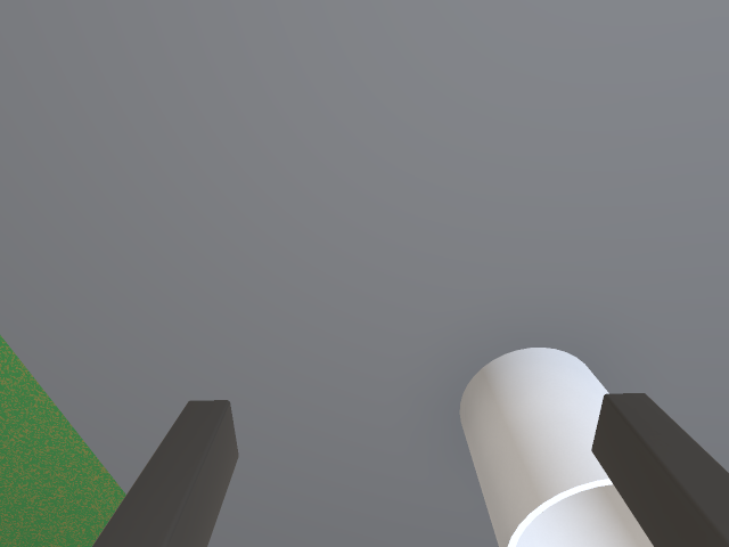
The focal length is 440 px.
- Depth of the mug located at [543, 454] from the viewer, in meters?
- 0.166m
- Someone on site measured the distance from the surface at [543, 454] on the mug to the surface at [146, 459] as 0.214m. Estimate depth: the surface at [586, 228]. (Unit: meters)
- 0.199m
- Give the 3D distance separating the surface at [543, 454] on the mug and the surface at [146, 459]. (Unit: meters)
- 0.214m
